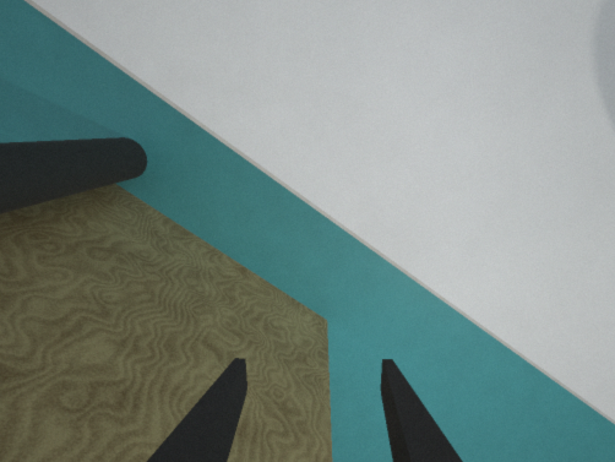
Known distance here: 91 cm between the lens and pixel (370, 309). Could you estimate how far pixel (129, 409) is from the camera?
41.1 cm
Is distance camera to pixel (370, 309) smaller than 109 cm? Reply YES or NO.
YES
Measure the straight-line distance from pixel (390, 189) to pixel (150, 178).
79.3 cm
